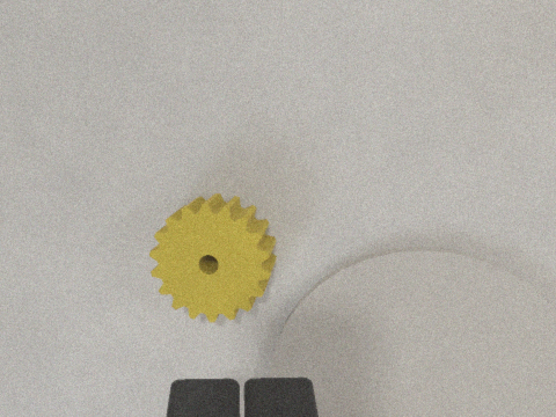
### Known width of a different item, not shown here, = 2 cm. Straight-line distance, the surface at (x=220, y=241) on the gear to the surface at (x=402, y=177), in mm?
52 millimetres

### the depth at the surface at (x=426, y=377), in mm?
161 millimetres

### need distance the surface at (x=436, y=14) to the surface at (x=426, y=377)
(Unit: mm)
98 millimetres

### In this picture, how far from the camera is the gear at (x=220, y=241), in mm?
147 millimetres

